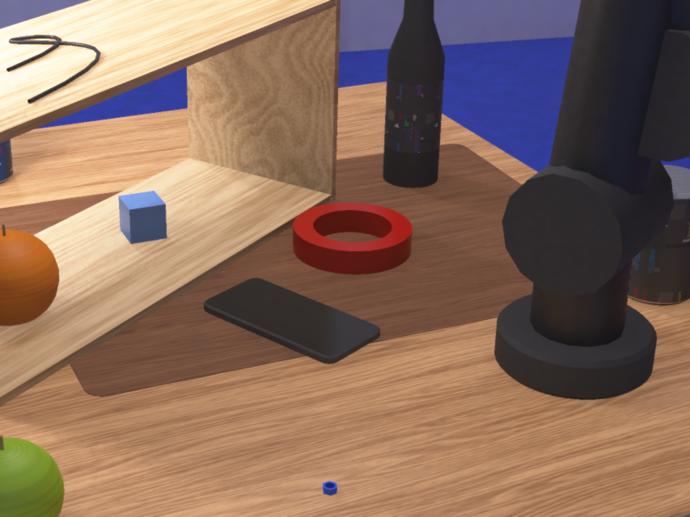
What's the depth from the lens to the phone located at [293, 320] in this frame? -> 116.7 centimetres
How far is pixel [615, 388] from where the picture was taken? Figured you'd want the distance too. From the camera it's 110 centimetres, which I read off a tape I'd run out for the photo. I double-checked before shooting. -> 110 centimetres
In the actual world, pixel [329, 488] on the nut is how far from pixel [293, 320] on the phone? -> 24.8 centimetres
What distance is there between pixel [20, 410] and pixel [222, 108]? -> 52 centimetres
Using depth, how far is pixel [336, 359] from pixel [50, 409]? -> 23.7 centimetres
